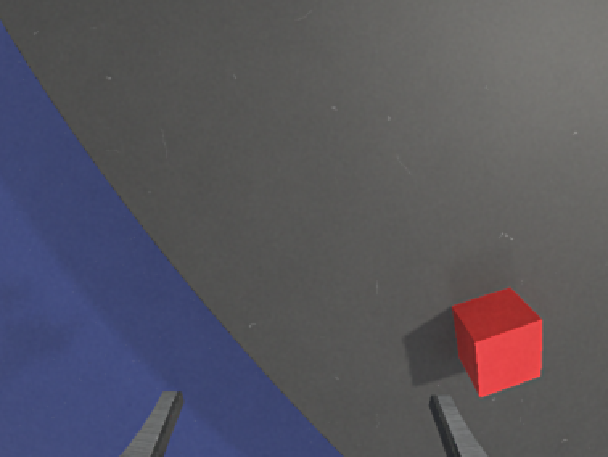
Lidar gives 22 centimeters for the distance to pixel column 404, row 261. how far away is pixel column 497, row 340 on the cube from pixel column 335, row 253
about 10.6 centimeters

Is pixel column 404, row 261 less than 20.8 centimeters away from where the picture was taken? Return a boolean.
false

